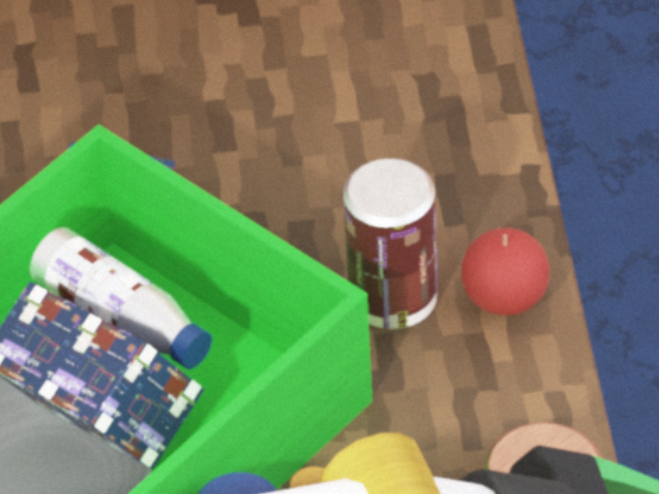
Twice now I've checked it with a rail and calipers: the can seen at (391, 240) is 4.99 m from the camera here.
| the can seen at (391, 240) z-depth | 4.99 m. |
